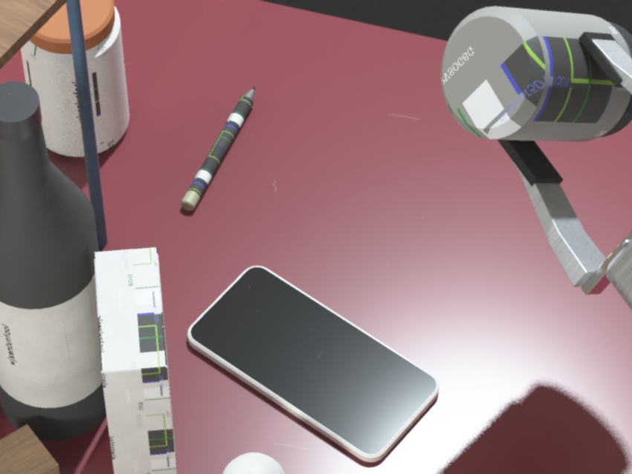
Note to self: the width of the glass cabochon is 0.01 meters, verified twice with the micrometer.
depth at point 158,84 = 1.88 meters
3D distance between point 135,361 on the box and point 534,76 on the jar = 0.28 meters
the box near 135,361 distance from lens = 1.53 meters
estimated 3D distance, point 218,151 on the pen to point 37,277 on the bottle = 0.3 meters
